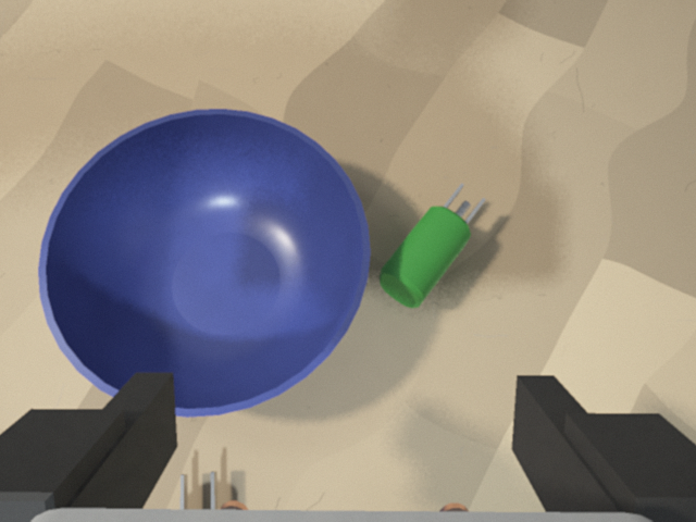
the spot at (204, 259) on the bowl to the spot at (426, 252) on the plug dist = 11 cm
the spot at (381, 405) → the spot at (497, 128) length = 17 cm
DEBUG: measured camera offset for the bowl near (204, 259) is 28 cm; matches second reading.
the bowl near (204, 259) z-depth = 28 cm
